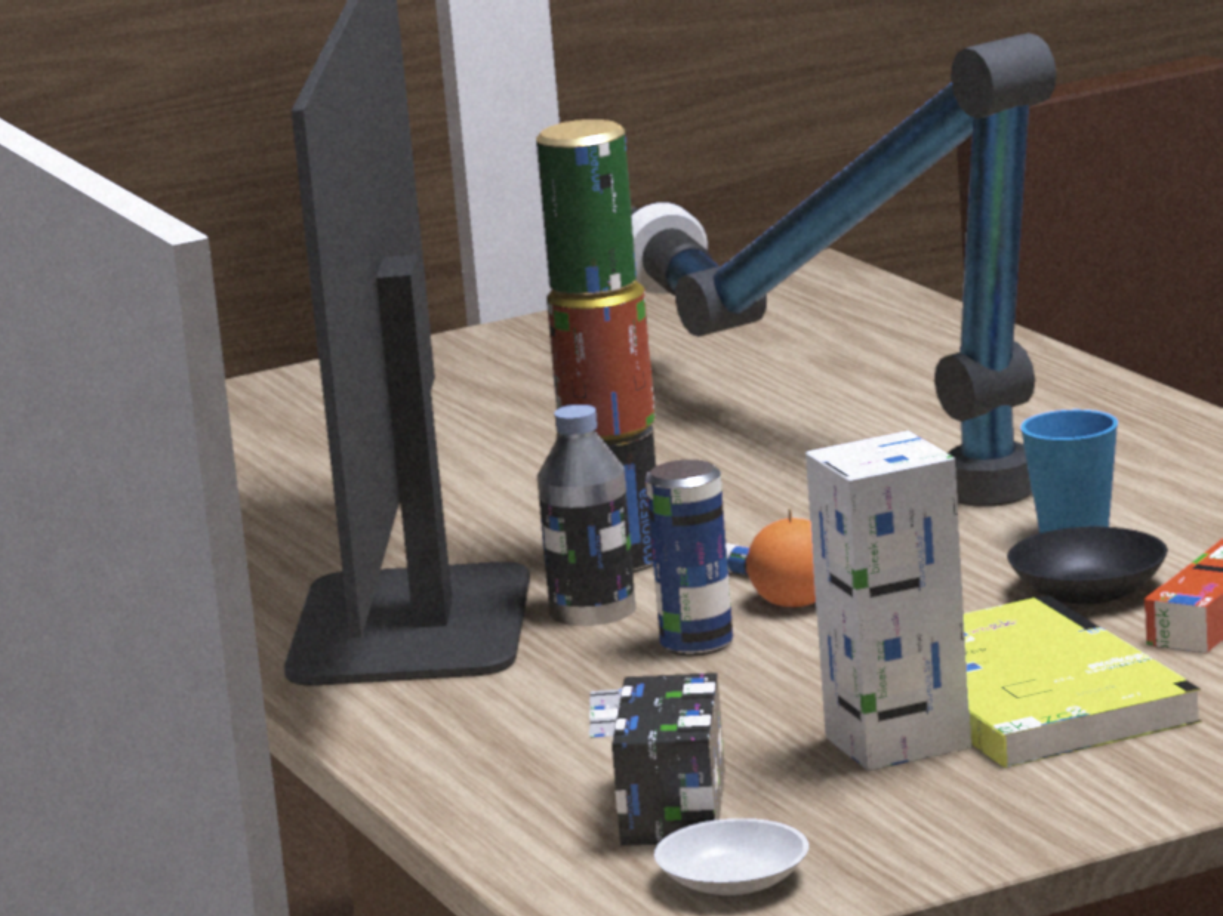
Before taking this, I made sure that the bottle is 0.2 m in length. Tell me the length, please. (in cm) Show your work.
Actual span ≈ 20.0 cm, as given
There's nothing to calculate: the length is 20.0 cm.
